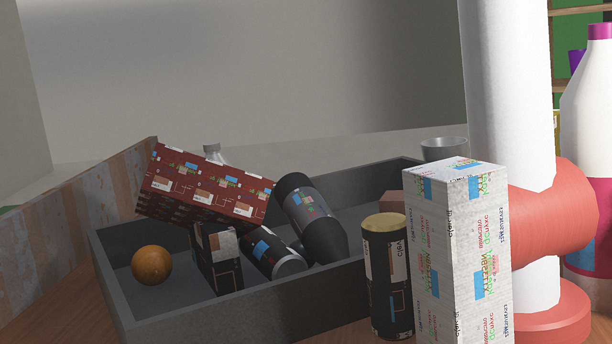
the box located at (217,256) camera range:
31.5 inches
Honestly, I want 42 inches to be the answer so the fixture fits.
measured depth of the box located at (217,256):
31.5 inches
